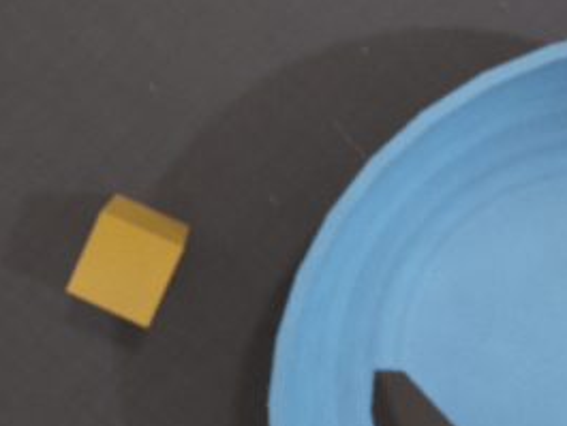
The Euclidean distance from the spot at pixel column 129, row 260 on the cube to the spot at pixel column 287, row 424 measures 4.9cm.
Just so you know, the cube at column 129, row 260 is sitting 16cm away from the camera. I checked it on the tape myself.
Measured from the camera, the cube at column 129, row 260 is 16cm away.
